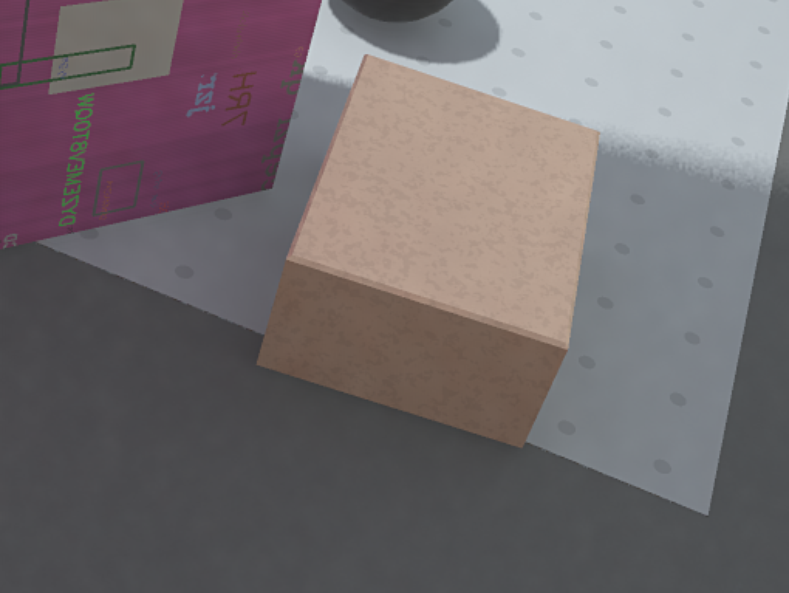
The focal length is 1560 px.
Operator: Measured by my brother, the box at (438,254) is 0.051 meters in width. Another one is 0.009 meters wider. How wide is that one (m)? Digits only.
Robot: 0.06
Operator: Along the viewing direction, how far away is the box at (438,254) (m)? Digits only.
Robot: 0.282
